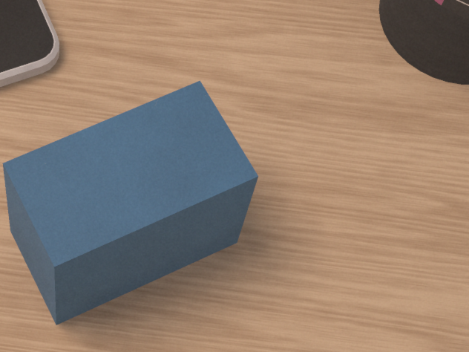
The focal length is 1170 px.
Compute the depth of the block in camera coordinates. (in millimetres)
Approximately 354 mm.
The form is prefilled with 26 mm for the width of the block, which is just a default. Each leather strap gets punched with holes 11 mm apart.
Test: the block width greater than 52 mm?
yes
